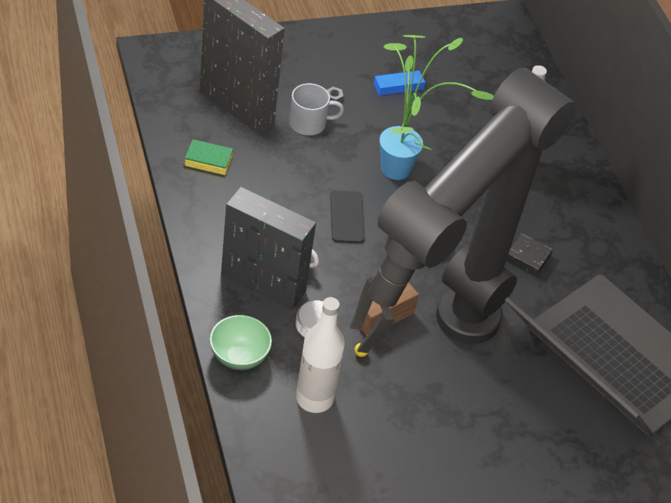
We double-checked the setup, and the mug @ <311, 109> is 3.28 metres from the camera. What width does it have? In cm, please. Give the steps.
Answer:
Distance ≈ 328.0 cm, as given
Endpoints: (292, 128), (327, 92)
Span in the image = √((327 - 292)² + (128 - 92)²) = 50 px
Focal length ≈ 1400 px
Physical span = distance × span in the image / focal length = 328.0 × 50 / 1400 = 11.7 cm
